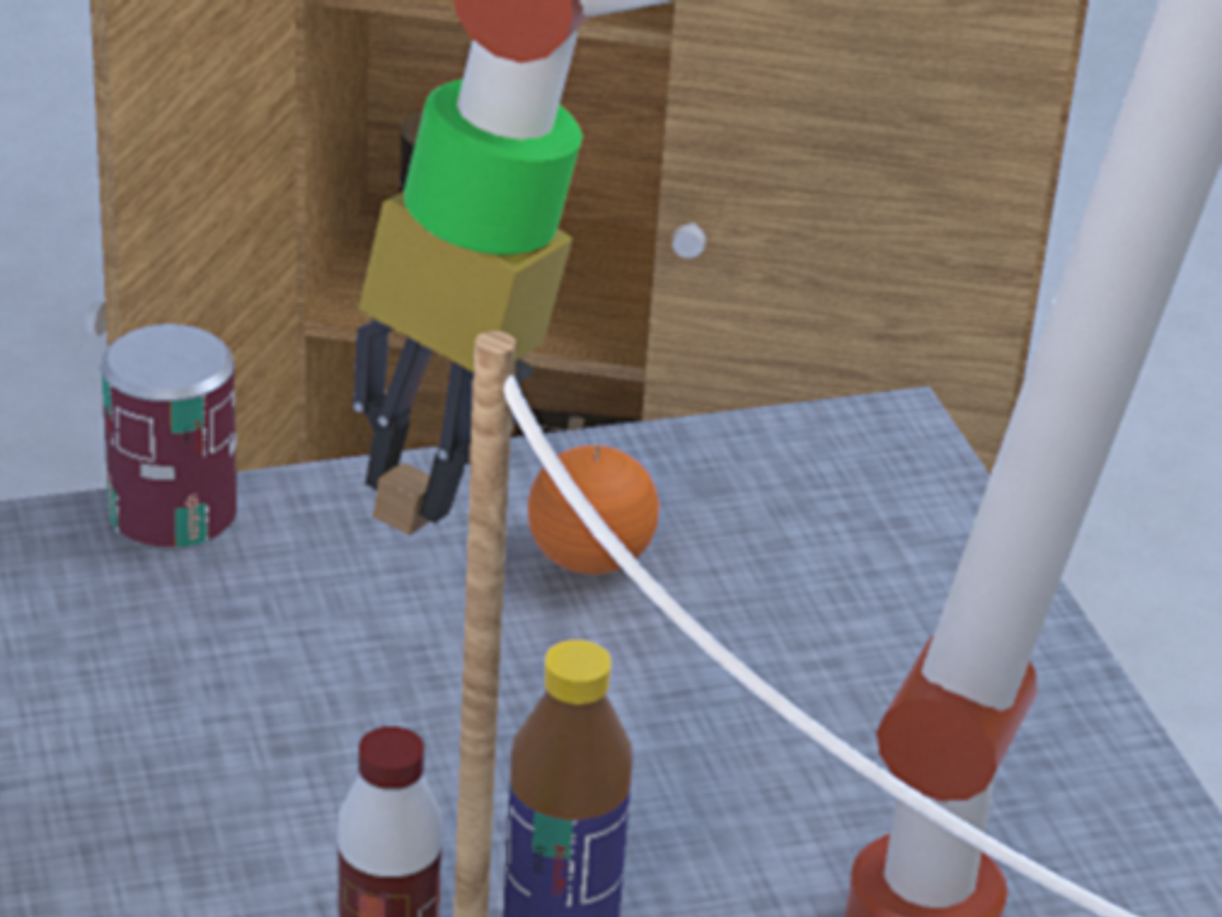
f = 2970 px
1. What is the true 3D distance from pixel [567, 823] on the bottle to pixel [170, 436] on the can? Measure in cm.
~40 centimeters.
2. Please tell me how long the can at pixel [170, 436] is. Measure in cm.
~13 centimeters.
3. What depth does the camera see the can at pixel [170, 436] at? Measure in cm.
~164 centimeters.
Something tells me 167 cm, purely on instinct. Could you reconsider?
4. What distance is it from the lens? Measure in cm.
~164 centimeters.
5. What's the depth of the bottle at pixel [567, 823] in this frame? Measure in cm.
~136 centimeters.
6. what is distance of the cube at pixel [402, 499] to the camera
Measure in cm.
~145 centimeters.
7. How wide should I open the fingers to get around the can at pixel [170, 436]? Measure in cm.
~7 centimeters.
